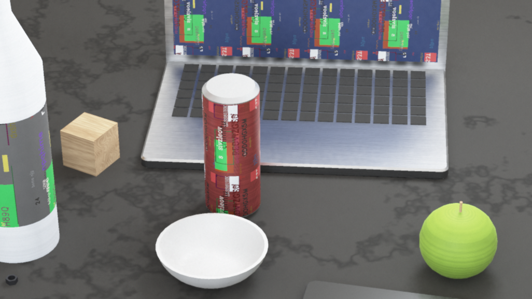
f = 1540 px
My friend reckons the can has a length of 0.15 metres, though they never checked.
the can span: 0.14 metres.
